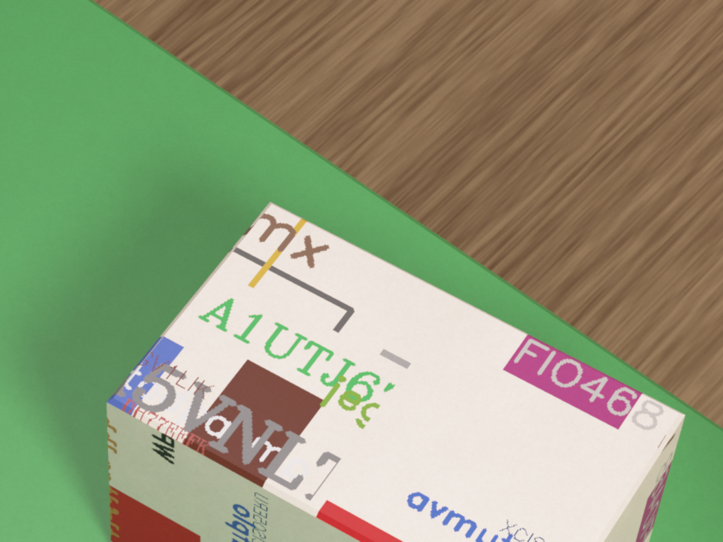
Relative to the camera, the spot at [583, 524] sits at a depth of 41.1 centimetres.
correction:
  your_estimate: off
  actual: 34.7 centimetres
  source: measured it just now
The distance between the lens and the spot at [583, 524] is 34.7 centimetres.
